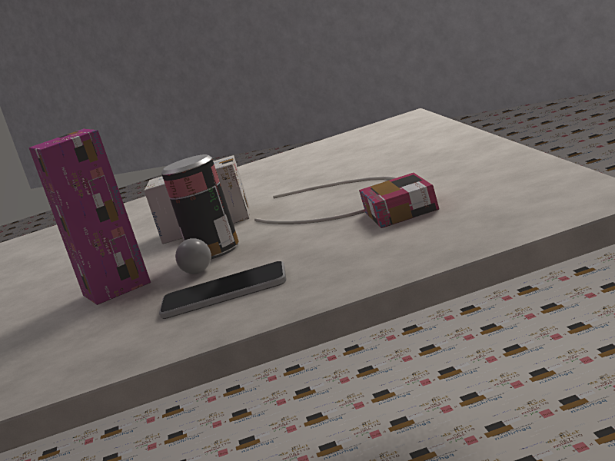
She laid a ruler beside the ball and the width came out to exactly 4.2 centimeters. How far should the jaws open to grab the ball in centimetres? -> 4.2
